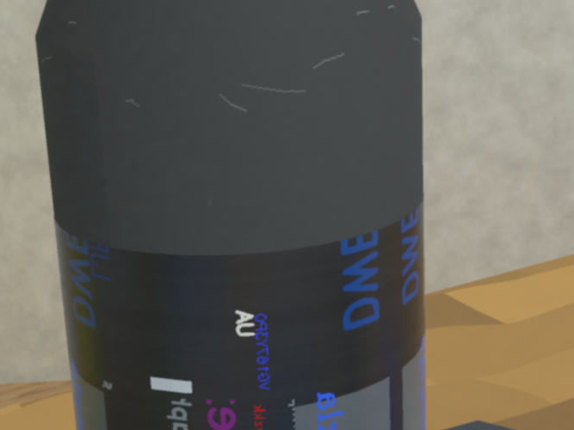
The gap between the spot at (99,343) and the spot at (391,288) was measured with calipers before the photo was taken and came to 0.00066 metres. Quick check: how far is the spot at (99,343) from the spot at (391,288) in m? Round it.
About 0.06 metres, going by the photo. Is 0.00066 metres a typo?
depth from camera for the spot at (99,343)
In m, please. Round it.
0.21 metres
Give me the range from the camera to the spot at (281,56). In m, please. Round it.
0.19 metres
